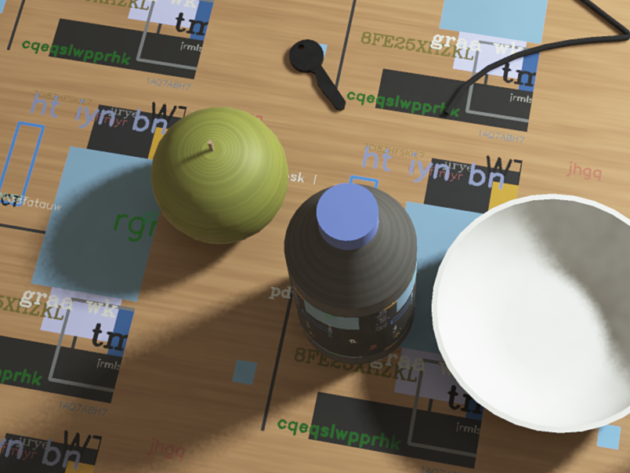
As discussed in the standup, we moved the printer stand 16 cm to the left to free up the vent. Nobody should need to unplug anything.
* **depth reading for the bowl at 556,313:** 78 cm.
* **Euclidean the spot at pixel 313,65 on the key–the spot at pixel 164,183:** 14 cm.
